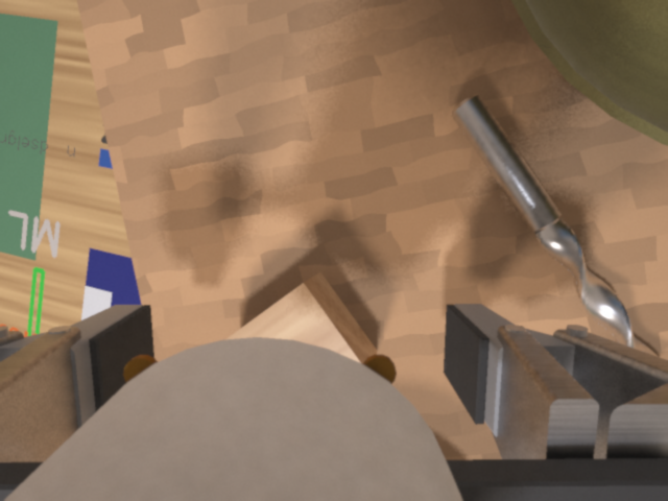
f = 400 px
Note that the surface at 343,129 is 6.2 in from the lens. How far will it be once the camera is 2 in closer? 4.2 in.
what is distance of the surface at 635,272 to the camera 5.6 in.
